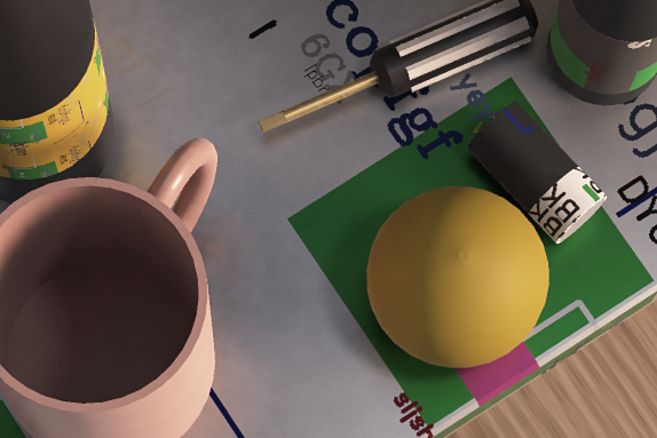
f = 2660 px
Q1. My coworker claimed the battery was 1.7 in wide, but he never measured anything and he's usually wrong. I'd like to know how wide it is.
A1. 1 in

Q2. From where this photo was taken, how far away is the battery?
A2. 39 in

